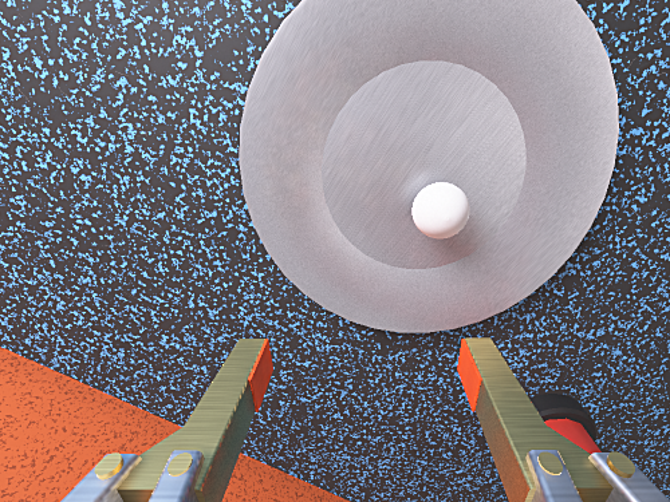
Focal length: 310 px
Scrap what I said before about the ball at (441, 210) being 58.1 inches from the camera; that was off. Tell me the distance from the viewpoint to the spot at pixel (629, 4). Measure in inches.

I'd say 6.8 inches.

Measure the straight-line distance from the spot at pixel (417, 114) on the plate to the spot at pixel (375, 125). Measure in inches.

~1.2 inches

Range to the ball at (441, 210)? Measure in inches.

Maybe 7.6 inches.

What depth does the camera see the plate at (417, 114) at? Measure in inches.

Its depth is about 8.2 inches.

